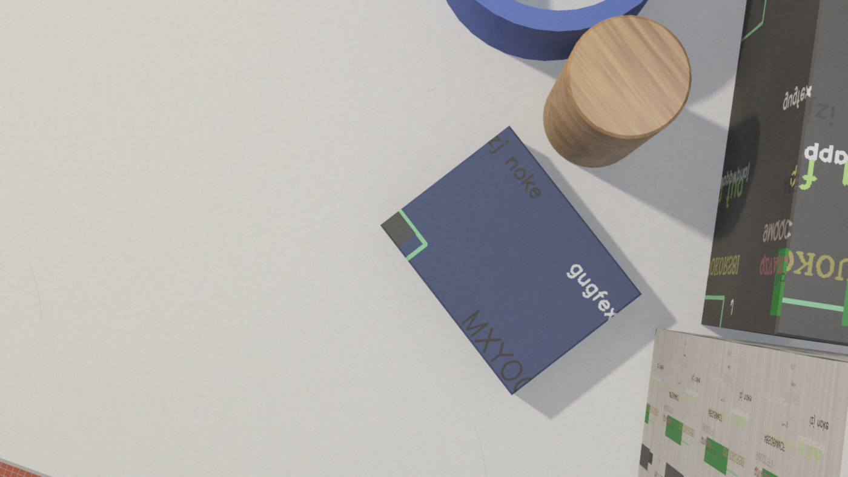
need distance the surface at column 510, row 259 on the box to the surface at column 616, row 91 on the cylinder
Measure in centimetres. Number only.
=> 8.6
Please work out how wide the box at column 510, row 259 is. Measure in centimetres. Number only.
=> 8.1
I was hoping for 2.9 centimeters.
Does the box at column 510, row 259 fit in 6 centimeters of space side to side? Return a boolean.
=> False
